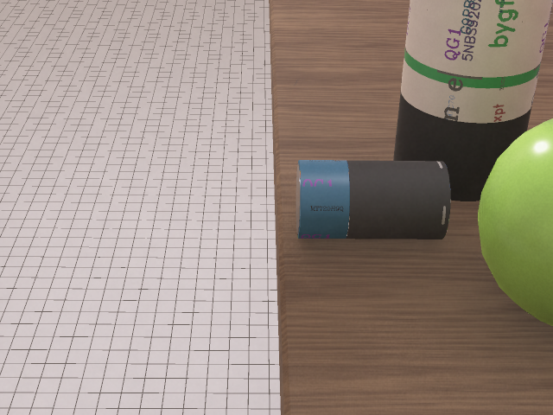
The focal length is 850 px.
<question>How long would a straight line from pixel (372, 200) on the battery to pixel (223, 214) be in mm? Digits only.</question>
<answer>1714</answer>
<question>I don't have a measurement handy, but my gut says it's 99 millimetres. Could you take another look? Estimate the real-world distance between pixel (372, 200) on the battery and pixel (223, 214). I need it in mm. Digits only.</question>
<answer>1714</answer>
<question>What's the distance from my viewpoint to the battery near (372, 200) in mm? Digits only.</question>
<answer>343</answer>
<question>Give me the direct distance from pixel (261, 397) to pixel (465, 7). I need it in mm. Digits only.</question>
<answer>1268</answer>
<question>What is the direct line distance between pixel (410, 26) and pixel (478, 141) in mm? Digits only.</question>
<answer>58</answer>
